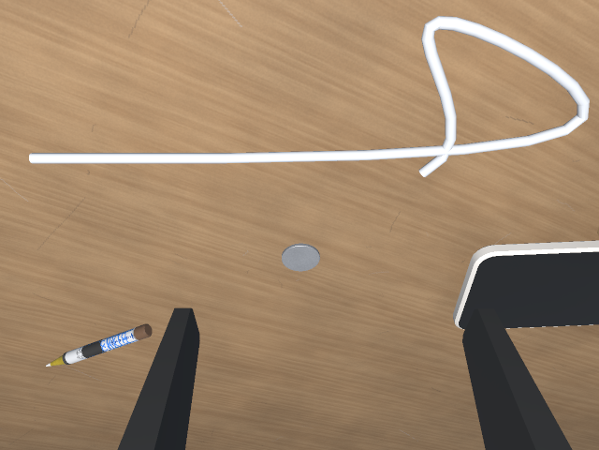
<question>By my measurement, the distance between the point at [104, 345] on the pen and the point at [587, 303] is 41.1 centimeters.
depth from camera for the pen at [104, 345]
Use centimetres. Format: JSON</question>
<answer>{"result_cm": 41}</answer>
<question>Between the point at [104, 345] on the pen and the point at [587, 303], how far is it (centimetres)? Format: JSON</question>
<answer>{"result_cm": 41.1}</answer>
